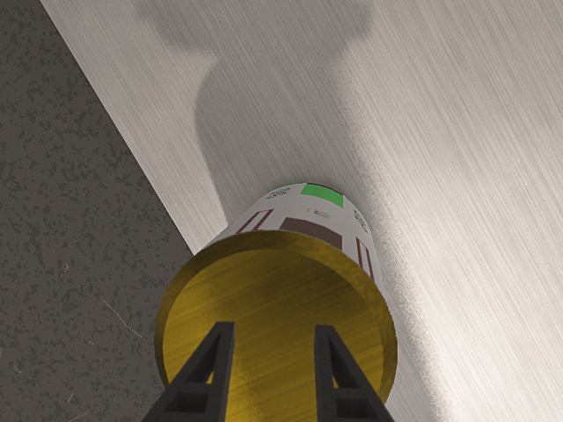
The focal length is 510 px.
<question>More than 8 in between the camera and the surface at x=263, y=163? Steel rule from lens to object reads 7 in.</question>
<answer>no</answer>
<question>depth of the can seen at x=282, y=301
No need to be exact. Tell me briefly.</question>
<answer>Depth: 4 in.</answer>
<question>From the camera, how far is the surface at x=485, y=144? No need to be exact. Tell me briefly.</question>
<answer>7 in from the camera.</answer>
